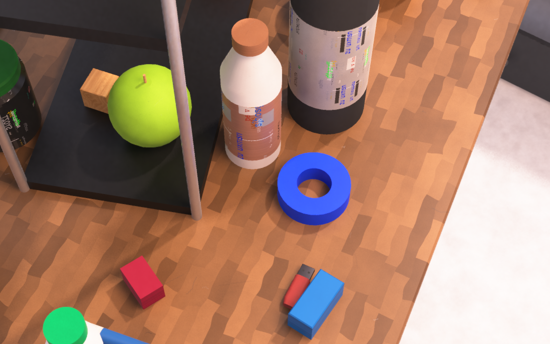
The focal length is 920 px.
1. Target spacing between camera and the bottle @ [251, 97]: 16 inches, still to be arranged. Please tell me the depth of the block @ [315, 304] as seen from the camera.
around 30 inches
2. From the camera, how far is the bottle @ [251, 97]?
around 31 inches
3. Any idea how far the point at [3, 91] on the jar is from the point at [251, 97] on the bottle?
around 9 inches
